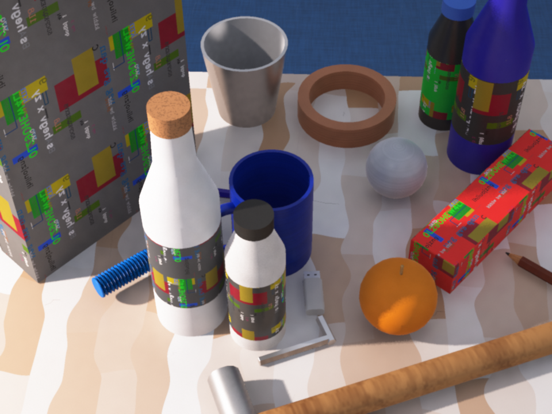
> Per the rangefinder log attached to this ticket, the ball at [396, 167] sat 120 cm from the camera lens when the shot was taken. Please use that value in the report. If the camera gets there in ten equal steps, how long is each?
12 cm
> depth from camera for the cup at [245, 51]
135.4 cm
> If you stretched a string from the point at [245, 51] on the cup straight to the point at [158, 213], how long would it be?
44.3 cm
